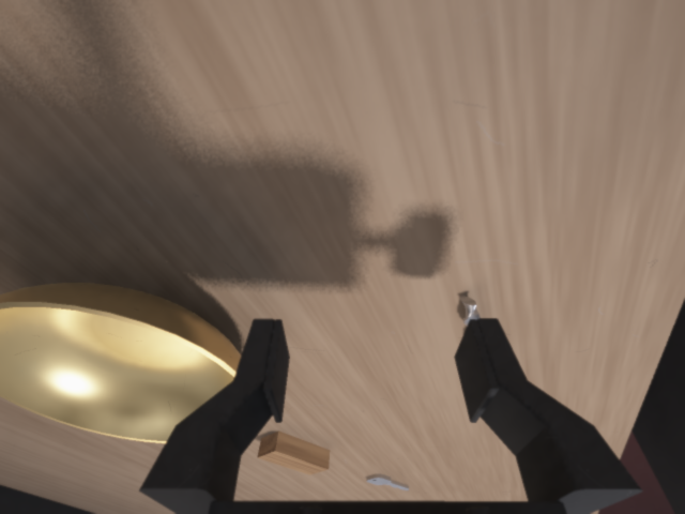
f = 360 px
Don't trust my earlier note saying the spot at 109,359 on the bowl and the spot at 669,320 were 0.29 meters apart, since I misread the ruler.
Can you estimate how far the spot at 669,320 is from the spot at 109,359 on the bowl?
roughly 0.293 meters
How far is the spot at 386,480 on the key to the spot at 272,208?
roughly 0.323 meters
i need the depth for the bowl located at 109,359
roughly 0.207 meters
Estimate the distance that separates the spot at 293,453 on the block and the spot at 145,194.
roughly 0.234 meters
